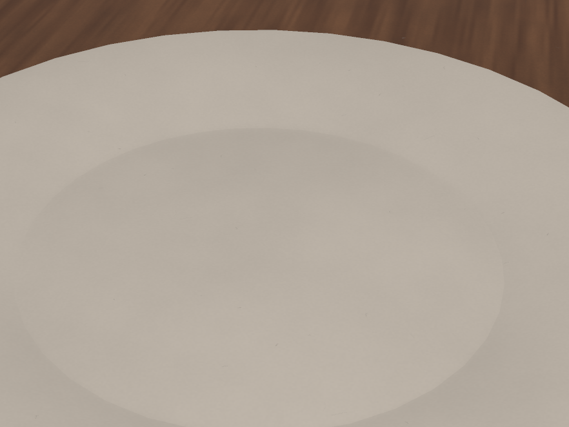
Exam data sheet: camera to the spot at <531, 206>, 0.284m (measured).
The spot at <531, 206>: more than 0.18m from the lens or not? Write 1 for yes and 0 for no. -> 1
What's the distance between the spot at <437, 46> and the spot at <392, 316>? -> 0.168m
